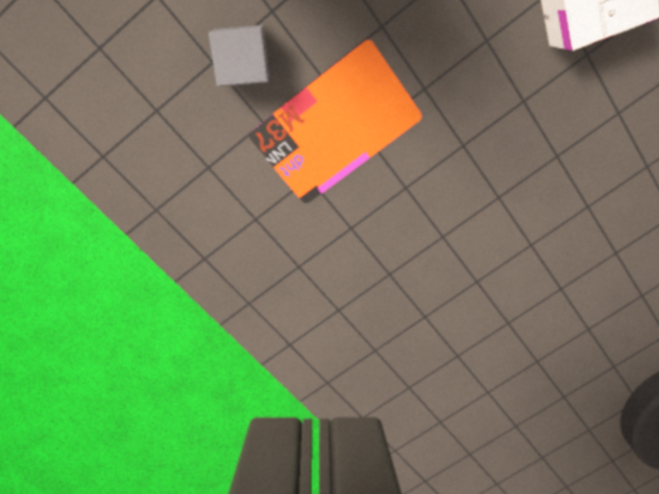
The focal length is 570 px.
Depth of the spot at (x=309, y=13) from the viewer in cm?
29.9 cm
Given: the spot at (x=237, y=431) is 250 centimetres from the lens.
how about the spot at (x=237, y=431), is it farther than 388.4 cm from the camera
nope
